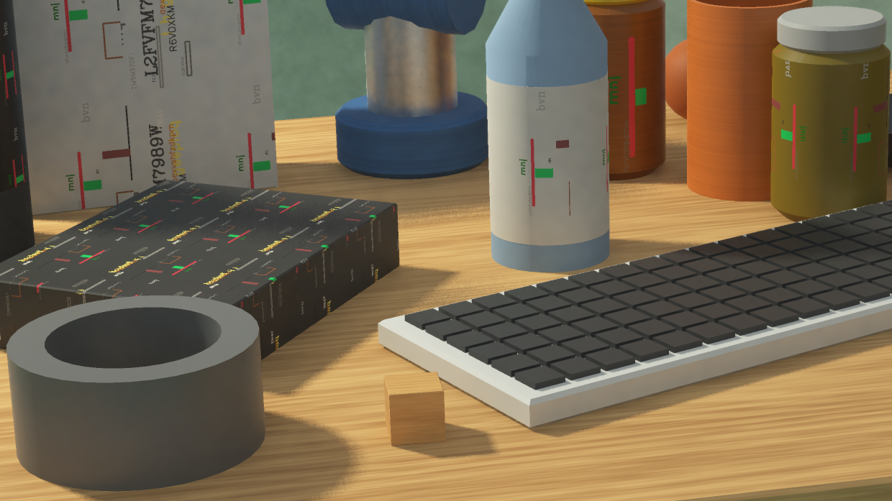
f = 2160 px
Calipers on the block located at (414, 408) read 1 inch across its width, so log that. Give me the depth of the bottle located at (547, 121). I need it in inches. 44.1 inches.
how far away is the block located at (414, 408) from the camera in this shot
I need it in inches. 36.5 inches.
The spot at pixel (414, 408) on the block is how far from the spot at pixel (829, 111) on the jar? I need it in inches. 14.5 inches.
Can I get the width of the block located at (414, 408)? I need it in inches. 1 inch.
